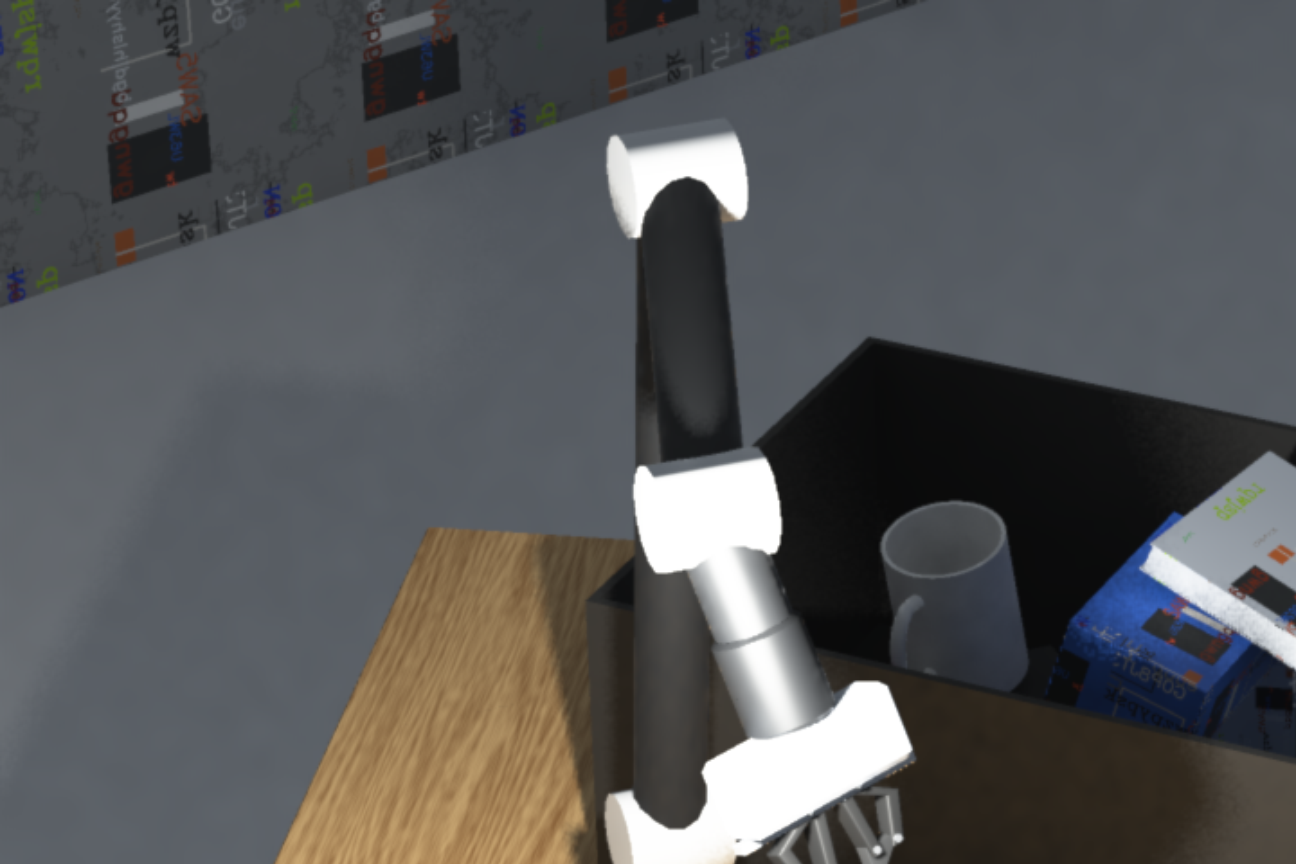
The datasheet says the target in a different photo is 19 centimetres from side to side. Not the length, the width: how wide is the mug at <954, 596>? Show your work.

Distance ≈ 453.7 cm
Opposite edges: (891, 604), (1015, 592)
Apparent size = √((1015 − 891)² + (604 − 592)²) = 125 px
Focal length ≈ 7020 px
Actual size = distance × apparent size / focal length = 453.7 × 125 / 7020 = 8.1 cm
